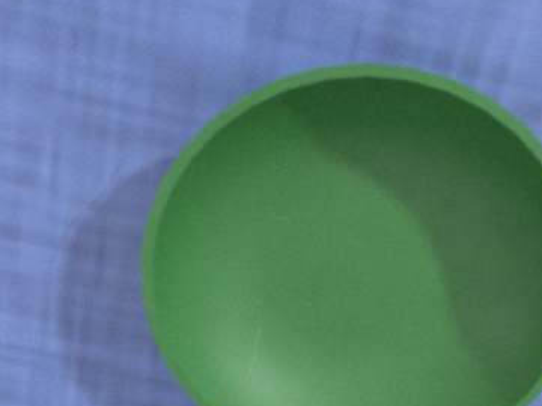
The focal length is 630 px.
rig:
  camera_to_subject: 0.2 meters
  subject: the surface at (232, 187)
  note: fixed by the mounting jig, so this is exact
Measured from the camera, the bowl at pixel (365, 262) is 0.209 meters away.
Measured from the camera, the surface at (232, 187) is 0.2 meters away.
